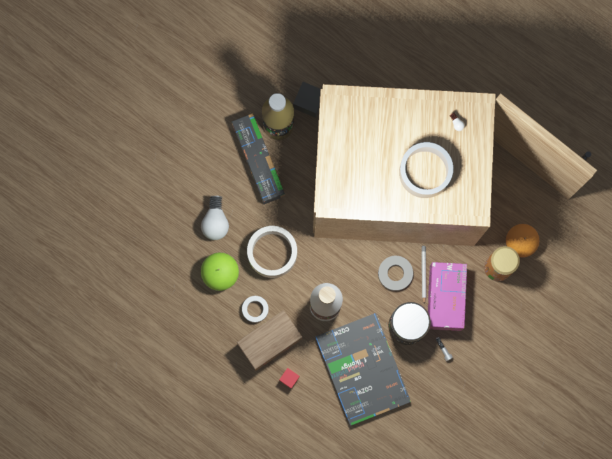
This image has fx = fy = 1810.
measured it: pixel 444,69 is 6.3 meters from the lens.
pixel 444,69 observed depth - 6.3 meters
